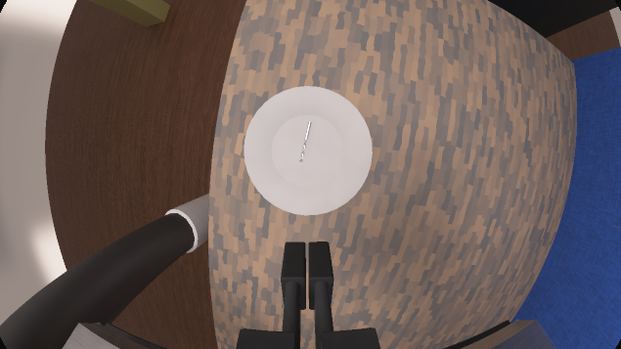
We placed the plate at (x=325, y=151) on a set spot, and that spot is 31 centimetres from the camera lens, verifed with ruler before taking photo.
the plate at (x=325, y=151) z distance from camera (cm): 31
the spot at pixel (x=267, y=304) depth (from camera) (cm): 37
